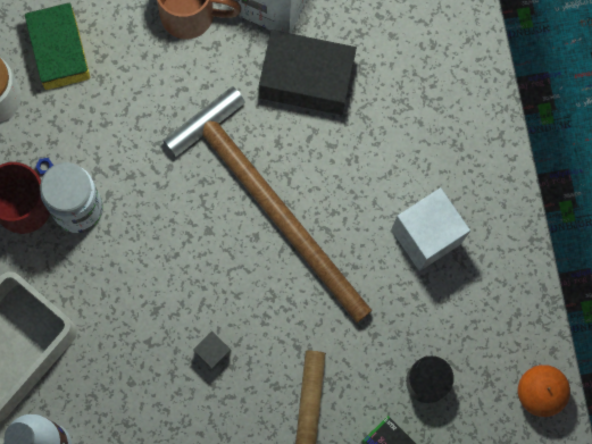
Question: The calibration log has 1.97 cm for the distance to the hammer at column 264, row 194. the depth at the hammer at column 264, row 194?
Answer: It looks closer to 1.97 m, so I'd double-check that 1.97 cm.

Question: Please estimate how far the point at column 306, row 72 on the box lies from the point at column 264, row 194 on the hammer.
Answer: 0.16 m or so.

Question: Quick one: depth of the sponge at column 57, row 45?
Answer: It's roughly 1.98 m from the lens.

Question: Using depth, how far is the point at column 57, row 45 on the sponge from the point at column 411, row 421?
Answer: approx 0.63 m

